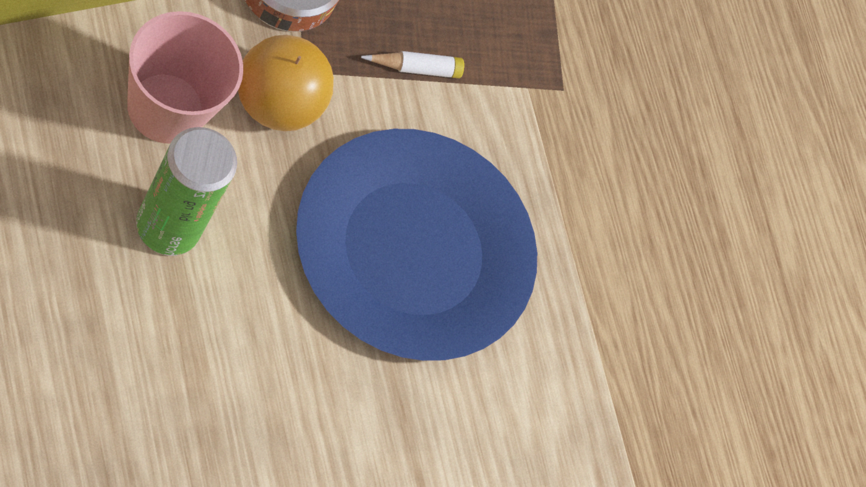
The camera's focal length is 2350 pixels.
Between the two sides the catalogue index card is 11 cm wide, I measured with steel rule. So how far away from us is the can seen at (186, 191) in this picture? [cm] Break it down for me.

Real size ≈ 5.2 cm
Edge pixels: (155, 176), (216, 207)
Apparent size = √((216 − 155)² + (207 − 176)²) = 68 px
Distance = focal length × real size ÷ apparent size = 2350 × 5.2 ÷ 68 = 179.7 cm
